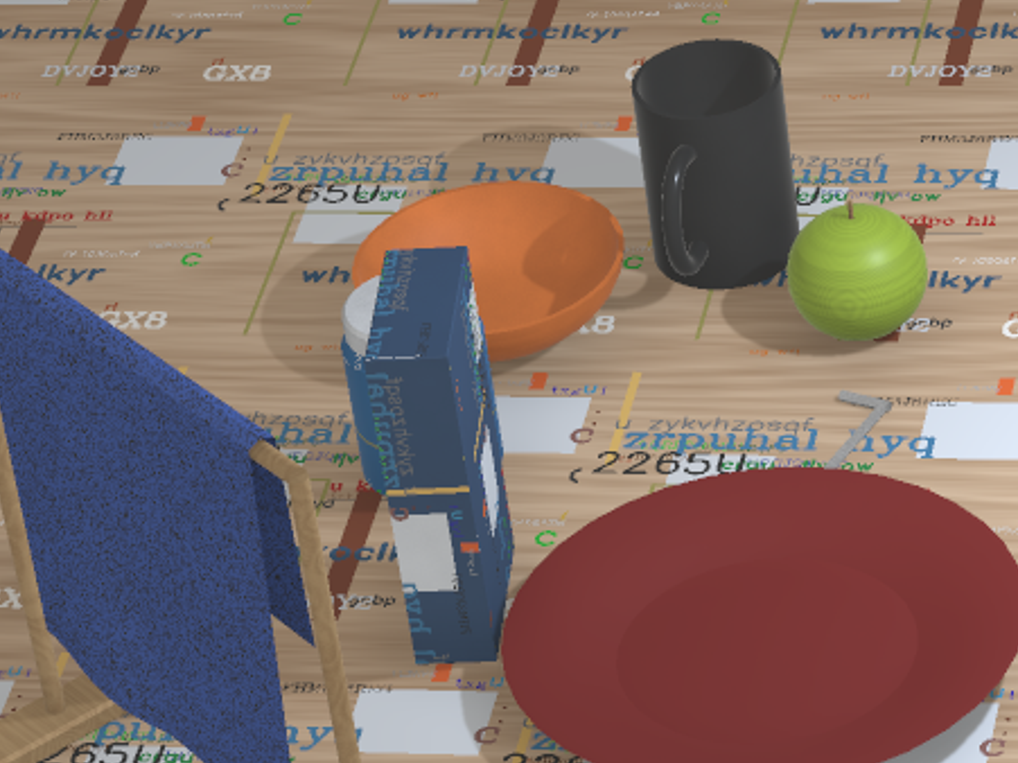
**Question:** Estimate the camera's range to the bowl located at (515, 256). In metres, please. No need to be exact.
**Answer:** It's about 3m away.

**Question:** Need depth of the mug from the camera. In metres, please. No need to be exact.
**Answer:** About 2.9m.

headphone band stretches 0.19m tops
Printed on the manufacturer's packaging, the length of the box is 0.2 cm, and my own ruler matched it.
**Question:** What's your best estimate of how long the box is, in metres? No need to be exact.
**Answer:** Roughly 0.2m. The 0.2 cm figure must have the wrong number or unit.

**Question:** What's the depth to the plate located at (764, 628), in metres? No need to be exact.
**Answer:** I'd say 2.7m.

